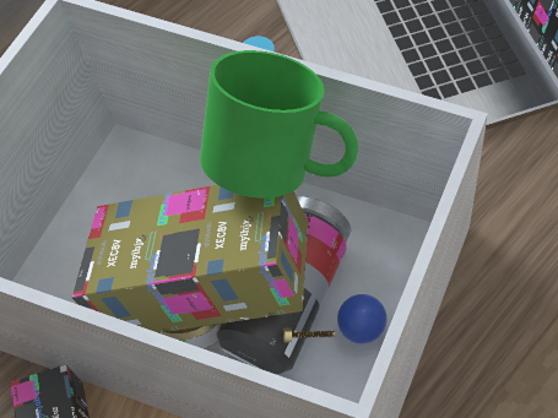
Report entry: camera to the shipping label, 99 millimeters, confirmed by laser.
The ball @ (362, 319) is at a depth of 691 millimeters.
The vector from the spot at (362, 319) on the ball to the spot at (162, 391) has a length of 169 millimeters.
